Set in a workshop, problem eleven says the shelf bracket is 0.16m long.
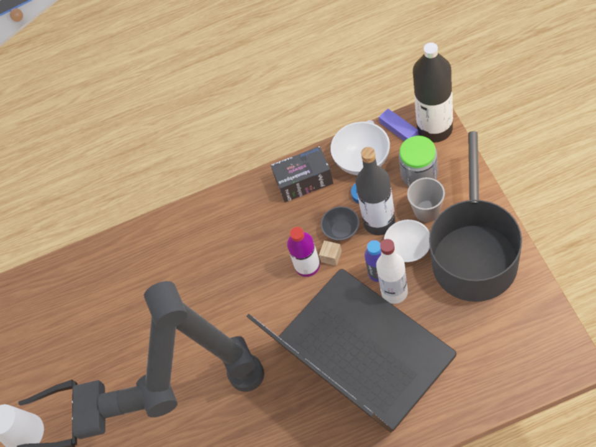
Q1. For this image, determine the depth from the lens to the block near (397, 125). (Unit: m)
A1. about 2.4m

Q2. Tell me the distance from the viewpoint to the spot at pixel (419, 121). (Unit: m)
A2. about 2.34m

